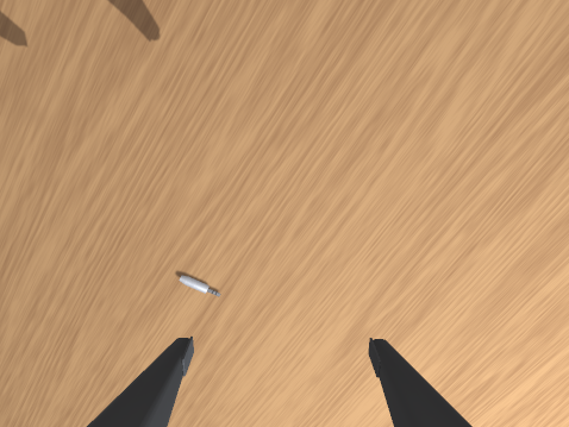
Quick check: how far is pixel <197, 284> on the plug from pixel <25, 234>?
roughly 160 mm

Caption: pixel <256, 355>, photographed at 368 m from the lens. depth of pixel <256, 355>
That 368 m doesn't fit this picture. I'd estimate 368 mm.

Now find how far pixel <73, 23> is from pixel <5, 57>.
roughly 60 mm

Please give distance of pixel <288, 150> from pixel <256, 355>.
roughly 222 mm

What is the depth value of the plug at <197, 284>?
roughly 327 mm

